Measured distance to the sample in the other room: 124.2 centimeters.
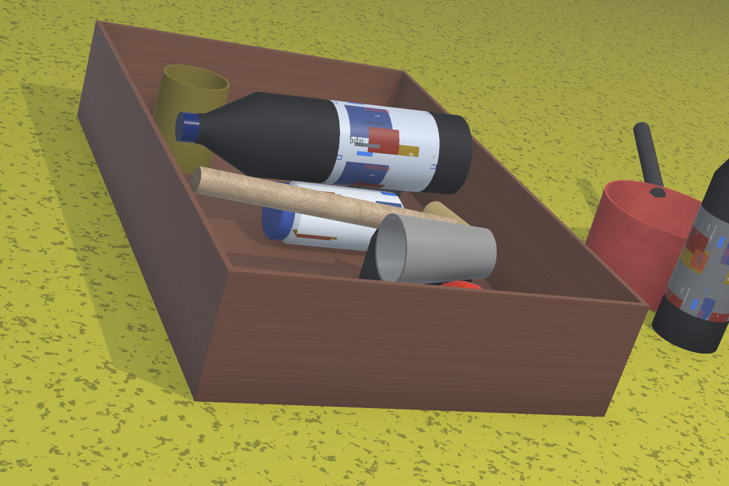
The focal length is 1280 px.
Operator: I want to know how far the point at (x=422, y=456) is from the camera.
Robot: 104.6 centimeters
